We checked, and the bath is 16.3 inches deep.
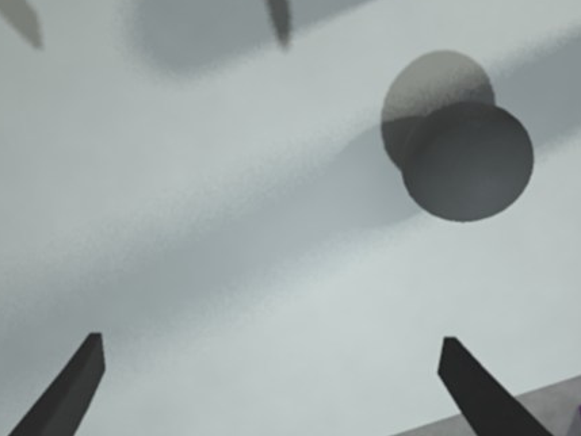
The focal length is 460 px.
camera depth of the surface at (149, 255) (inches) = 12
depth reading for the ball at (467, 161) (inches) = 9.4
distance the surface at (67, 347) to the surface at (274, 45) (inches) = 10
